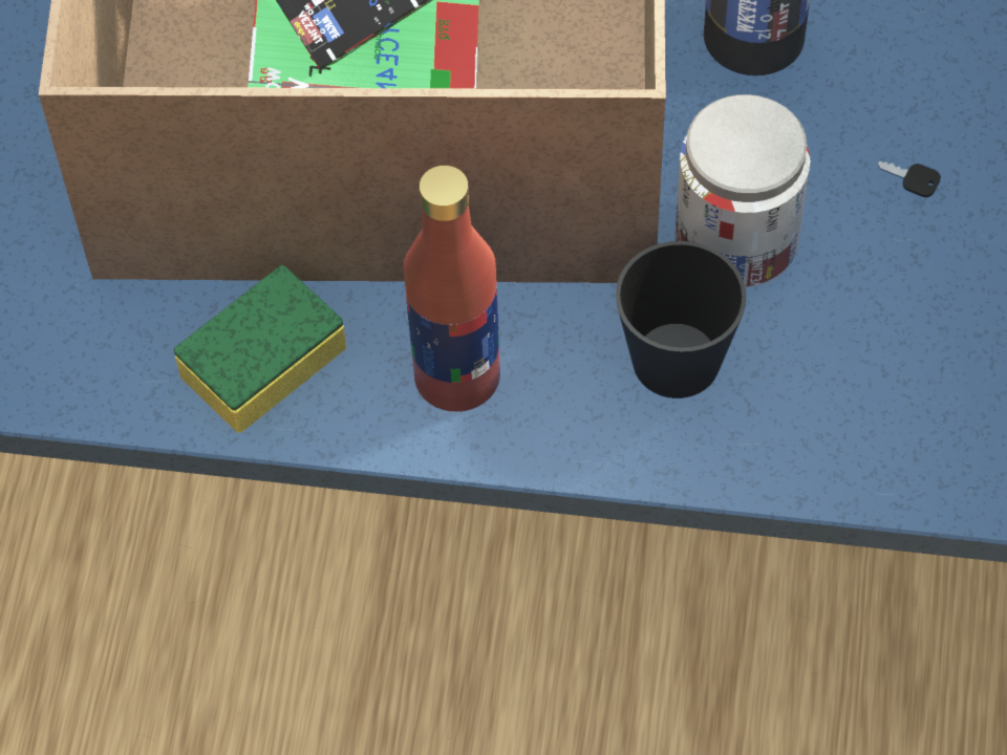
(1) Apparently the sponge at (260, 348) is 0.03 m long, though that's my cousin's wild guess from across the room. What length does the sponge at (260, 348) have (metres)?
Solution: 0.11 m
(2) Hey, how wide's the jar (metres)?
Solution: 0.09 m
